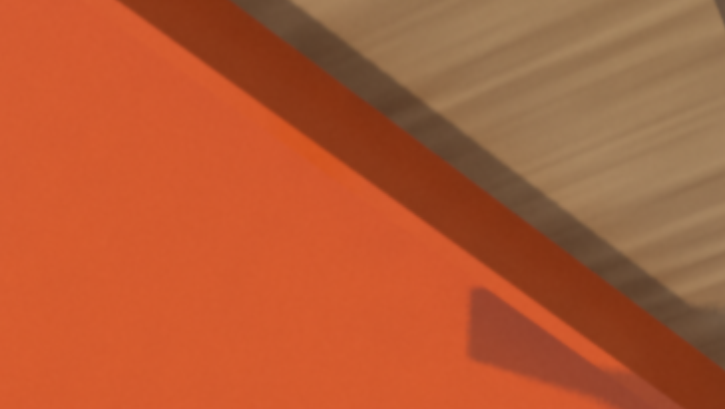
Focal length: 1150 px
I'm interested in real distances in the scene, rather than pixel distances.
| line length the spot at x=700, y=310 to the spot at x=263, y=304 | 2.6 in |
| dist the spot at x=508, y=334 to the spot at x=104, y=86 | 2.7 in |
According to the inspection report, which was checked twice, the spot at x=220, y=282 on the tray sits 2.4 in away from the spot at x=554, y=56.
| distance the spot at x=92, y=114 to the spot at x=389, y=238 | 1.8 in |
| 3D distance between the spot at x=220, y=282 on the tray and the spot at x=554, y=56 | 2.4 in |
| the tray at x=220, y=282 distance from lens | 6.9 in |
